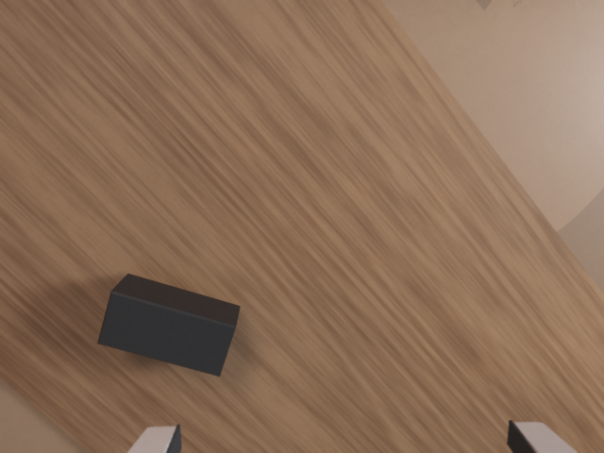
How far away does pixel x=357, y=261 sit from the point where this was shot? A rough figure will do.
Its depth is about 20 cm.

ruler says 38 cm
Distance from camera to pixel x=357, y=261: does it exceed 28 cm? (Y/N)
Y

